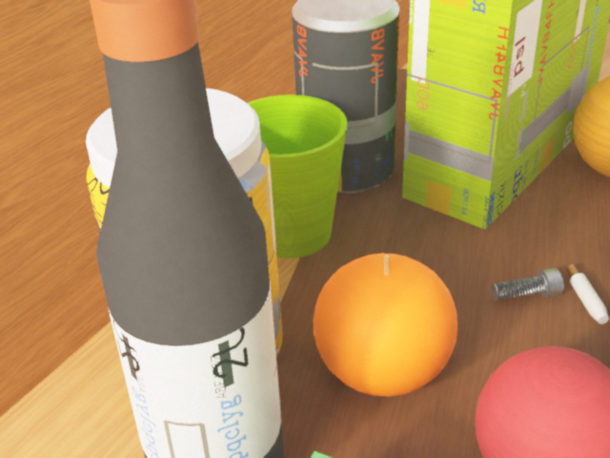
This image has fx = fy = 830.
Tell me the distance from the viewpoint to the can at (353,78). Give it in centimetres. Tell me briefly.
Along the camera's viewing axis, the can at (353,78) is 50.1 cm out.
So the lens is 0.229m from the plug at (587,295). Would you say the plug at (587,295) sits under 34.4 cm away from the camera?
yes
